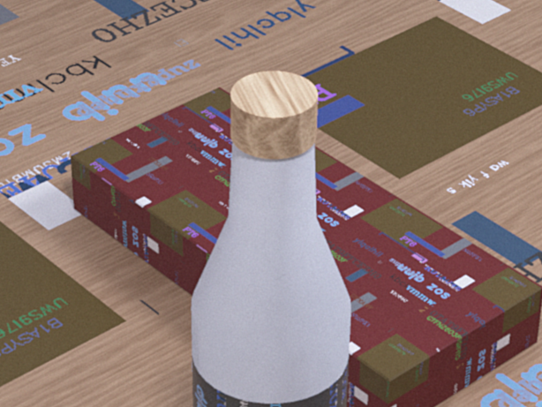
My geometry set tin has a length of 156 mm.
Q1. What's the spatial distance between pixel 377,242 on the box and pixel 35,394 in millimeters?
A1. 180

